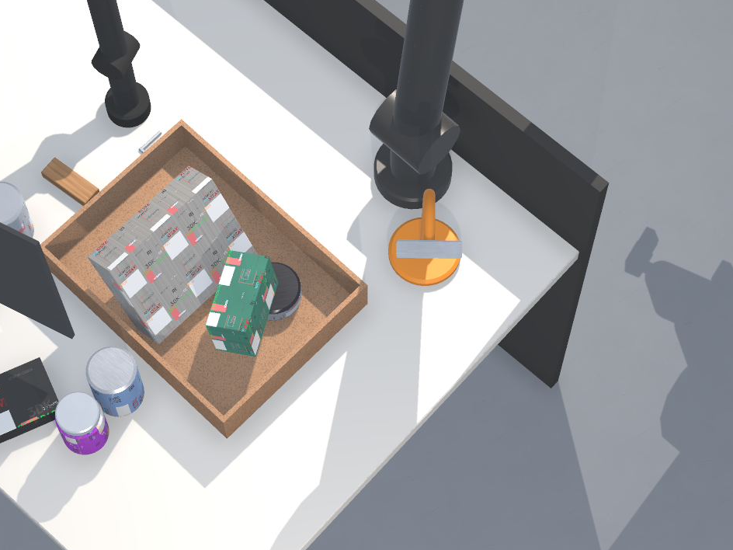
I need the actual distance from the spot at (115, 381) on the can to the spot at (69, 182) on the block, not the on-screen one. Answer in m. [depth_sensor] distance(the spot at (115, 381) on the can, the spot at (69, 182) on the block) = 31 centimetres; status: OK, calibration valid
0.31 m.
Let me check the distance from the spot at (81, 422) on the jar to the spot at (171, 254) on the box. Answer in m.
About 0.23 m.
